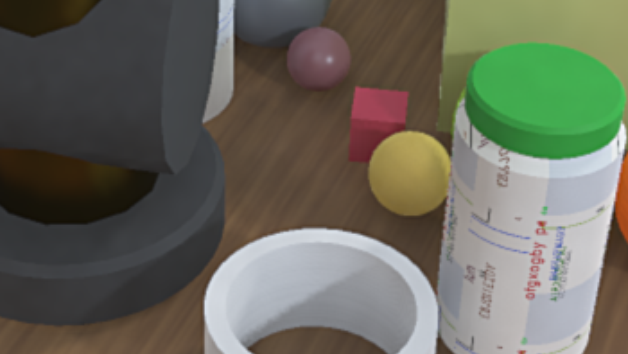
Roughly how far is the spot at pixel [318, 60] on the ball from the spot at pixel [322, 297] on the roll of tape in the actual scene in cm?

16.7 cm

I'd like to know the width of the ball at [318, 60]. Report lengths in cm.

3.3 cm

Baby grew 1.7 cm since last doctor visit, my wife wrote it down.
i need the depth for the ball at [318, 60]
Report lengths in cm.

75.9 cm

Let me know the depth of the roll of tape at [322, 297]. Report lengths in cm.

62.3 cm

